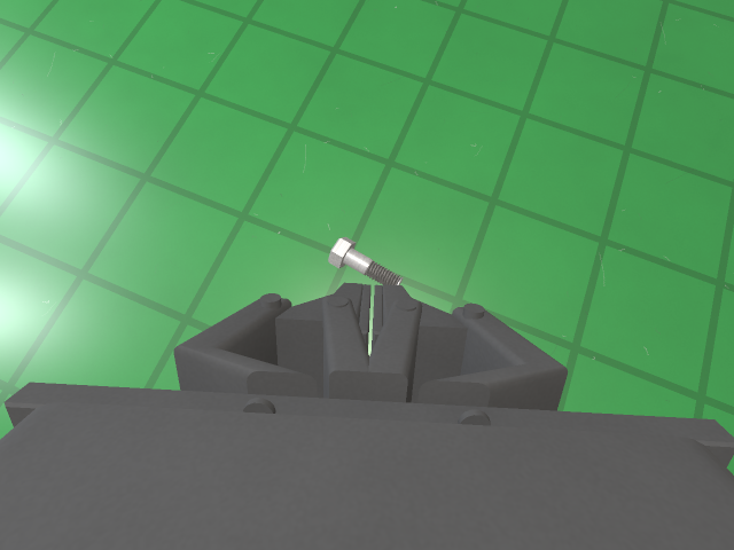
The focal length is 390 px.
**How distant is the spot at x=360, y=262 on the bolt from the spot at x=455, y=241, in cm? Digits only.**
4.8

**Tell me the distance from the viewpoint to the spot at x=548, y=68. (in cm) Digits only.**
21.5

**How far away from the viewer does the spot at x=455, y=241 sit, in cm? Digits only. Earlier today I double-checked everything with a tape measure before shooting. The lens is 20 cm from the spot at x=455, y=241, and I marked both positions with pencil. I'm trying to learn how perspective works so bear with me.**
20

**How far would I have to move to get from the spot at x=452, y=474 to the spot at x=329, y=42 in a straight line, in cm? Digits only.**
24.9

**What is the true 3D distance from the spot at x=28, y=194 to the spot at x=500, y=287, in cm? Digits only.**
24.8

